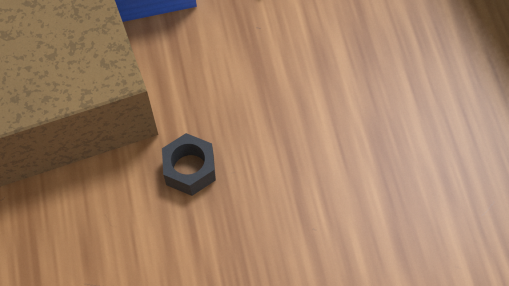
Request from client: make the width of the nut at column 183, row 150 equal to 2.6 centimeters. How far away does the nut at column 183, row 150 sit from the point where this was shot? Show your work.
True size ≈ 1.9 cm
Edge pixels: (163, 166), (214, 162)
Apparent size = √((214 - 163)² + (166 - 162)²) = 51 px
Focal length ≈ 880 px
Depth = focal length × true size / apparent size = 880 × 1.9 / 51 = 32.8 cm
